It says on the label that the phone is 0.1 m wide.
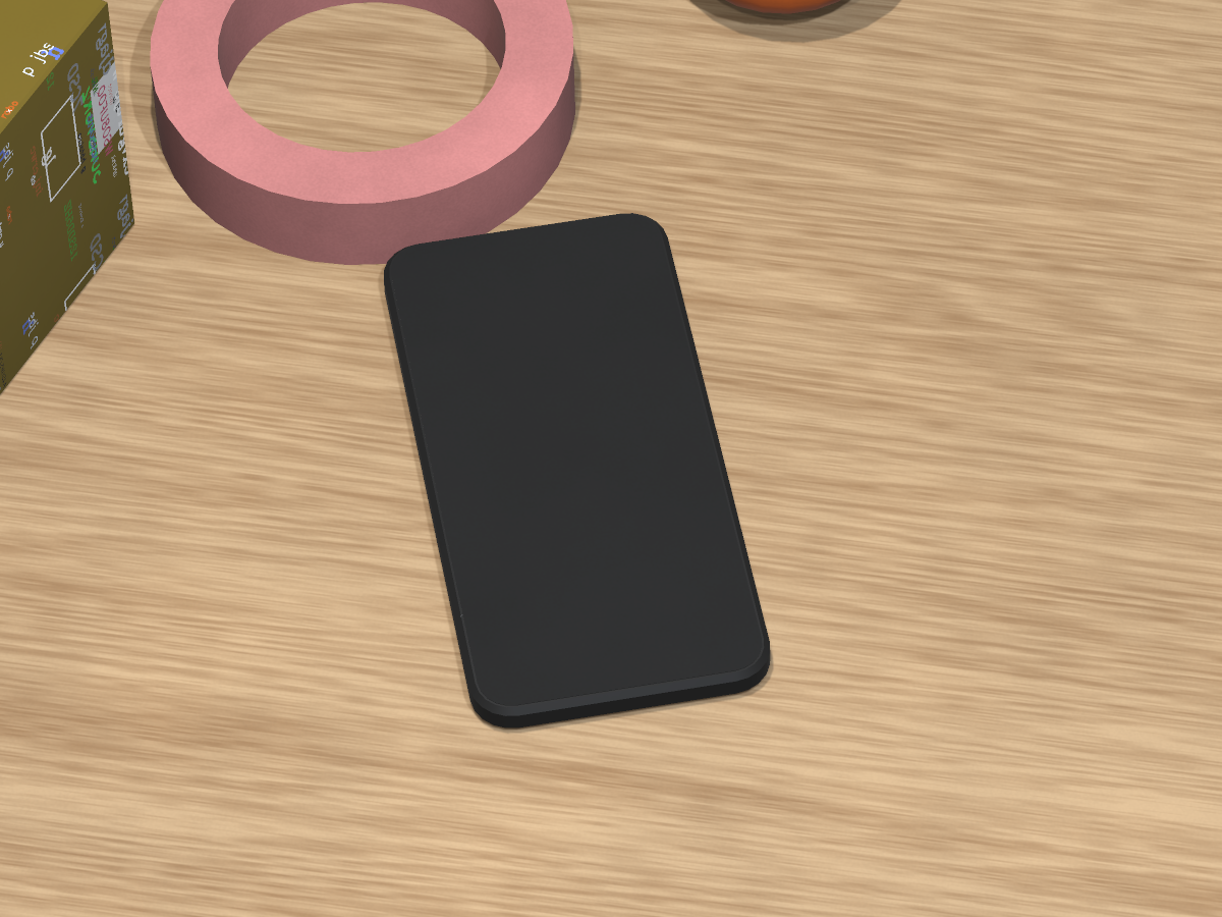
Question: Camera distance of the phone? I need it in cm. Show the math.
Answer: Real size = 10.0 cm (given)
Edges: (428, 499), (718, 438)
Apparent size = √((718 - 428)² + (499 - 438)²) = 296 px
Focal length ≈ 5730 px
Distance from the camera = focal length · real size / apparent size = 5730 · 10.0 / 296 = 193.6 cm
